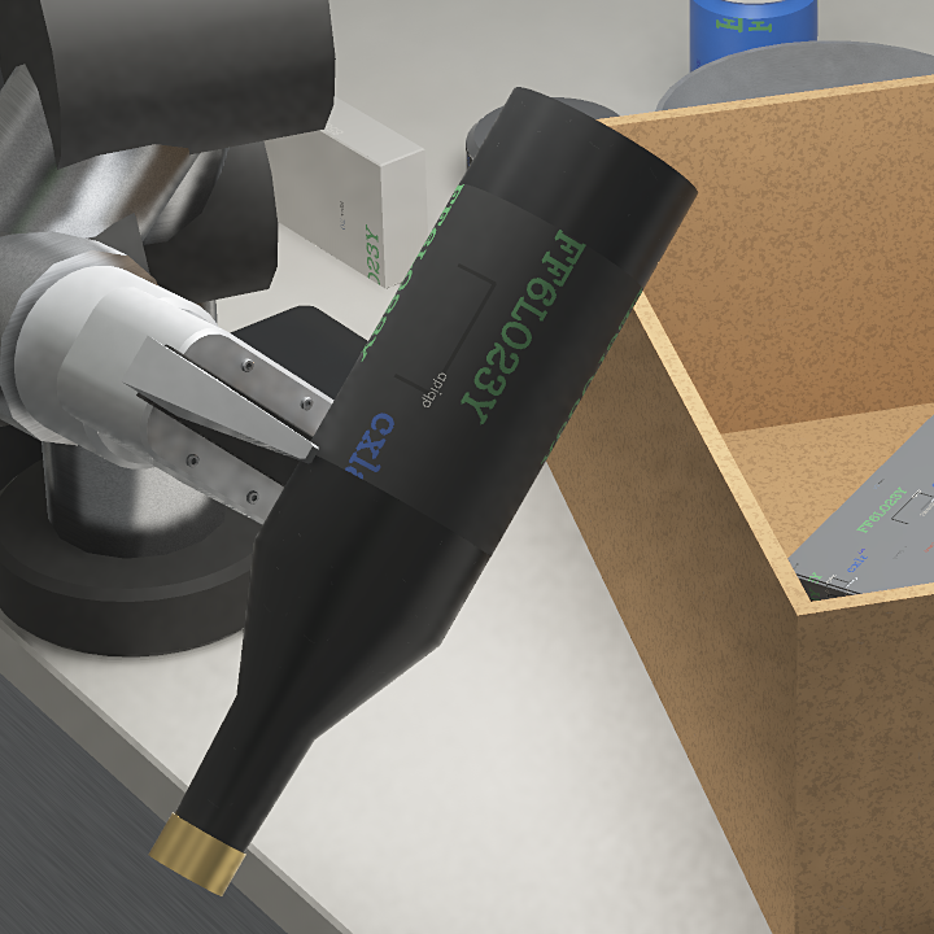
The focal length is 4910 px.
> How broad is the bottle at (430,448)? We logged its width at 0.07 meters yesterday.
0.07 meters
